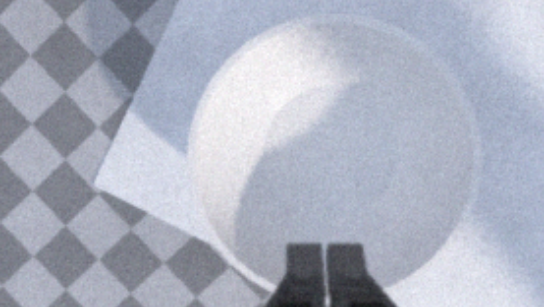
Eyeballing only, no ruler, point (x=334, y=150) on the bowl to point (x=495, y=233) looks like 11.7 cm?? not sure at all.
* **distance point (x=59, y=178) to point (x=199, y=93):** 7.5 cm
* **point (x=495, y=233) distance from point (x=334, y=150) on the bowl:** 8 cm
